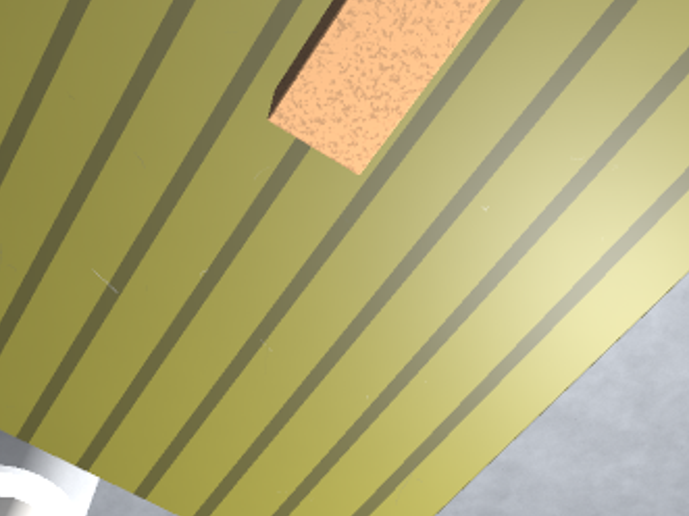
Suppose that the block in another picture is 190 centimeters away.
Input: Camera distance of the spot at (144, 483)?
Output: 54.3 centimeters
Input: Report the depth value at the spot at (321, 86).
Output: 36.3 centimeters
